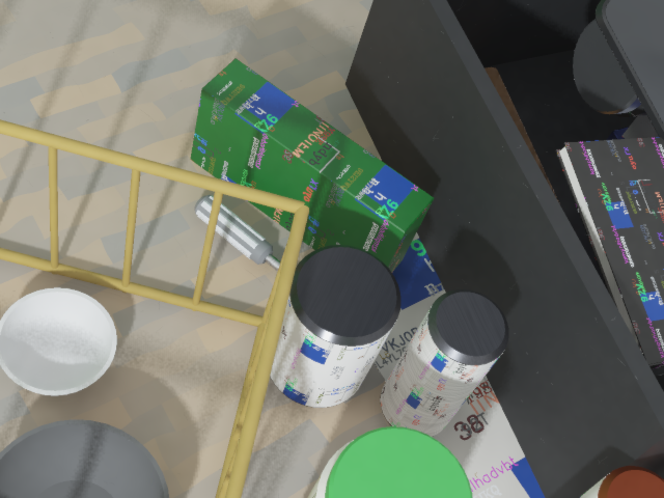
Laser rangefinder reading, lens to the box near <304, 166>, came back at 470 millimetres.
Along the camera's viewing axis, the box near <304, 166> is 470 millimetres out.
